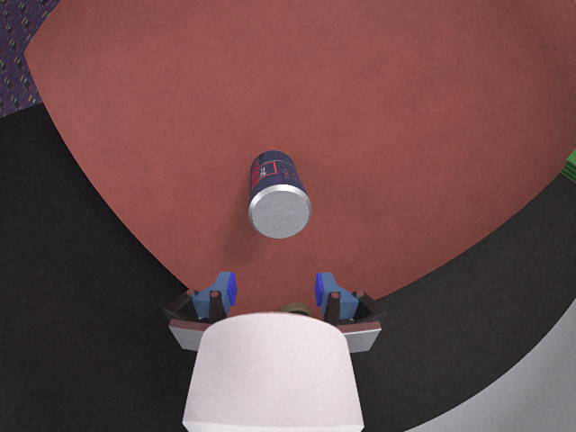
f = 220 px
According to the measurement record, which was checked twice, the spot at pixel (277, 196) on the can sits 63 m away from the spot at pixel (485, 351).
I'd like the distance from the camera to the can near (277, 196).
21.3 cm
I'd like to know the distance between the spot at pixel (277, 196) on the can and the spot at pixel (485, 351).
It looks closer to 63 cm, so I'd double-check that 63 m.
